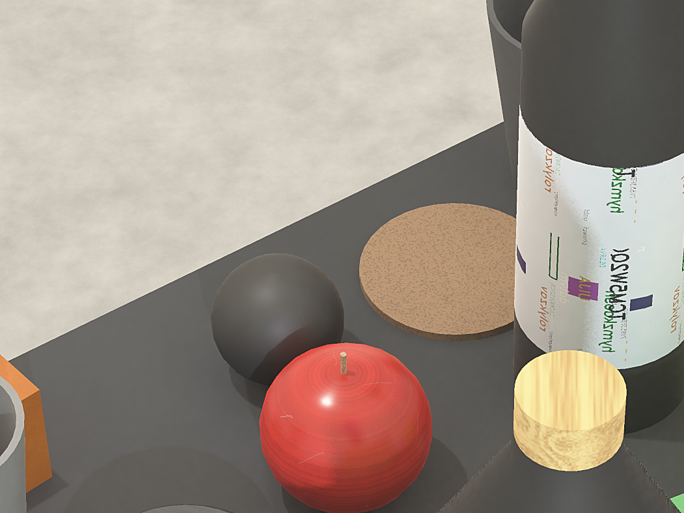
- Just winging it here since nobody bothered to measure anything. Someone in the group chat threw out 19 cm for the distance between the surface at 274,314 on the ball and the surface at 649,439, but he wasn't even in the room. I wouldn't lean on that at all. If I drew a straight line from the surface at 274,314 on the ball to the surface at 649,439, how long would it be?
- 16.6 cm
